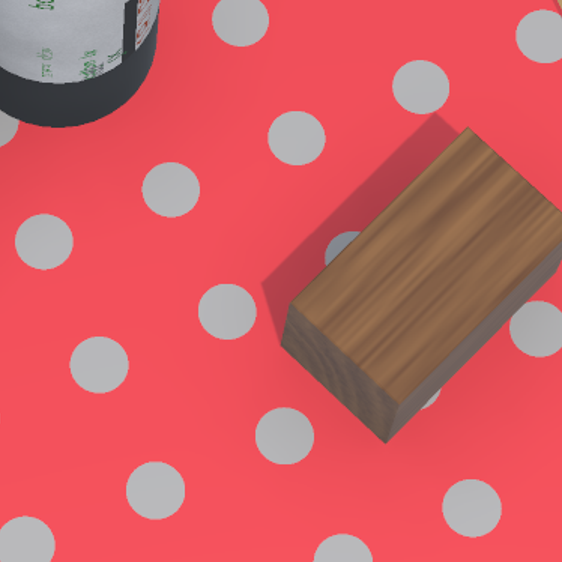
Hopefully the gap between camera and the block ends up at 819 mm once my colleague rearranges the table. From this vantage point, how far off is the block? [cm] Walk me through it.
Physical size ≈ 8.4 cm
Opposite edges: (324, 387), (527, 181)
Apparent size = √((527 - 324)² + (387 - 181)²) = 289 px
Focal length ≈ 3680 px
Distance = focal length · physical size / apparent size = 3680 · 8.4 / 289 = 107.0 cm
